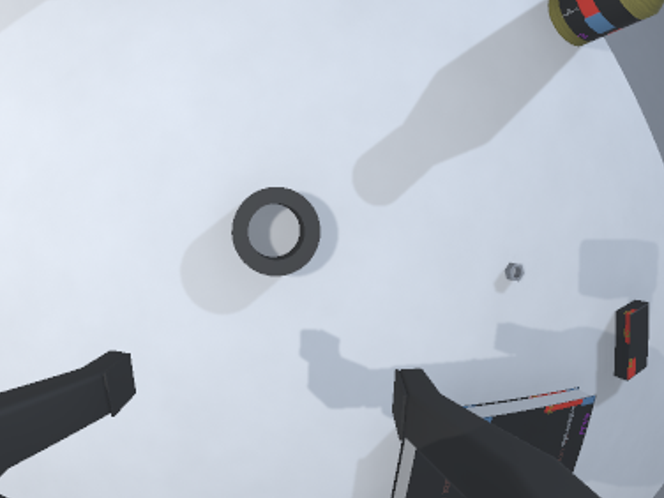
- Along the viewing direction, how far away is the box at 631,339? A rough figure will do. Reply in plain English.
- The box at 631,339 is at a depth of 31 cm.
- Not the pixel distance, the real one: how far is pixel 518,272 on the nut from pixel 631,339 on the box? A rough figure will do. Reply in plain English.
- The segment joining pixel 518,272 on the nut and pixel 631,339 on the box has a length of 16 cm.
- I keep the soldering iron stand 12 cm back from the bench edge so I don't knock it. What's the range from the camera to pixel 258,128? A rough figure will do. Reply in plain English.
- Measured from the camera, pixel 258,128 is 24 cm away.
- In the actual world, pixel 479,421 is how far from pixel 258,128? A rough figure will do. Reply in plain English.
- Measured in 3D, the distance from pixel 479,421 to pixel 258,128 is 20 cm.
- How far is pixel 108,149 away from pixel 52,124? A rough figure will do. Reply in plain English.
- Between pixel 108,149 and pixel 52,124, the distance is 5 cm.
